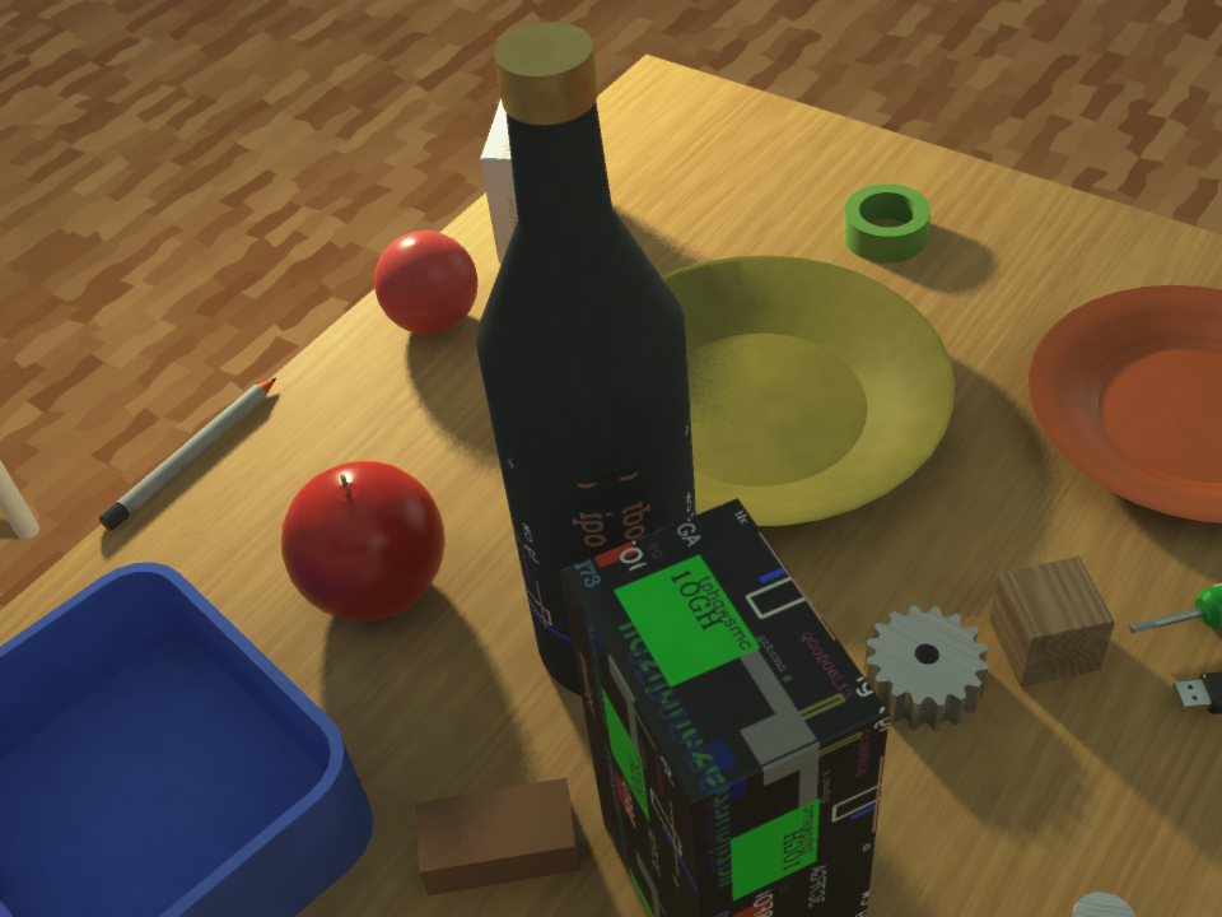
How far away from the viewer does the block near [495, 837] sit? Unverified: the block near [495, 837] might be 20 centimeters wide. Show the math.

True size ≈ 3.6 cm
Opposite edges: (487, 792), (502, 882)
Size in pixels = sqrt((502 - 487)^2 + (882 - 792)^2) = 91 px
Focal length ≈ 1430 px
Depth = focal length * true size / size in pixels = 1430 * 3.6 / 91 = 56.6 cm
